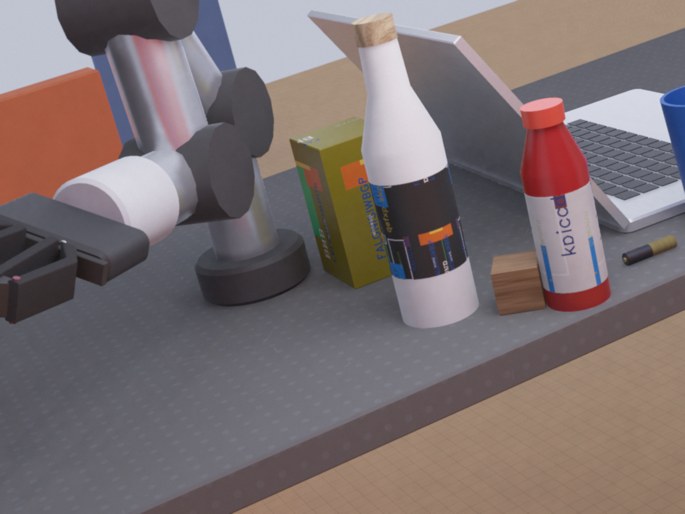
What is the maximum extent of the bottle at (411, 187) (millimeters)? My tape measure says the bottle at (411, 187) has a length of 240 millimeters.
240

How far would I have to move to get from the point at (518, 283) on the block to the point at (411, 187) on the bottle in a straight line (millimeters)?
109

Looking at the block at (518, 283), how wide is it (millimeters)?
36

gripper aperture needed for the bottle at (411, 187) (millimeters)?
60

